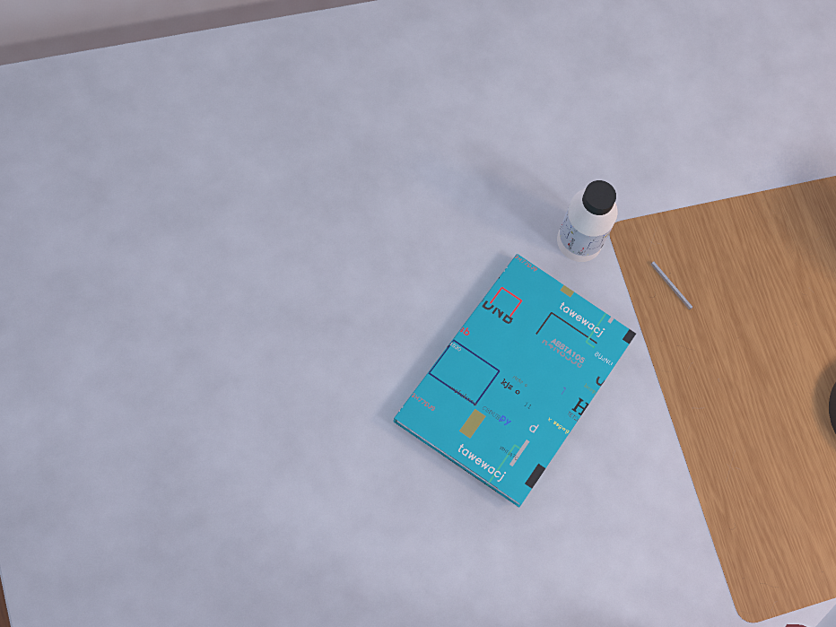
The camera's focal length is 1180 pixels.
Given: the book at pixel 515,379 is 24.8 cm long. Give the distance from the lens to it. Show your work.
Actual size ~ 24.8 cm (your figure)
Edge pixels: (456, 463), (573, 291)
Apparent size = sqrt((573 - 456)**2 + (463 - 291)**2) = 208 px
Depth = focal length * actual size / apparent size = 1180 * 24.8 / 208 = 140.7 cm
